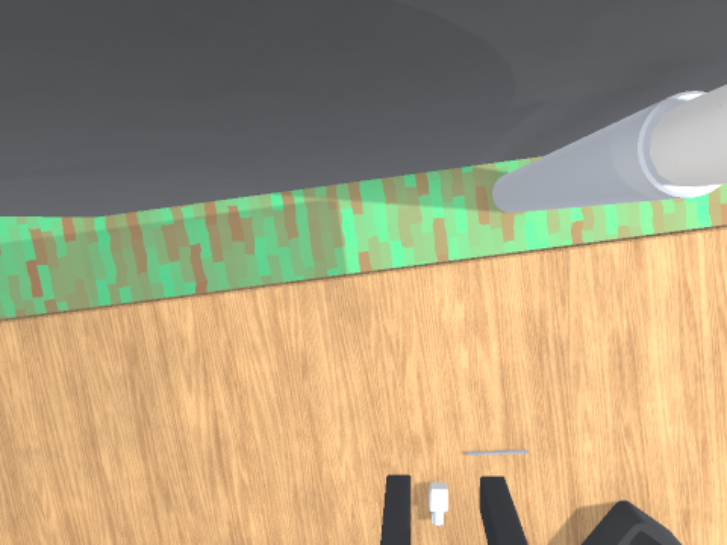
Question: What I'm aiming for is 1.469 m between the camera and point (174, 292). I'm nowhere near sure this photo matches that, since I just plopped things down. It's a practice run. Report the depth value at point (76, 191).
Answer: Roughly 0.694 m from the viewpoint.

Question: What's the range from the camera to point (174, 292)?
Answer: 1.122 m from the camera.

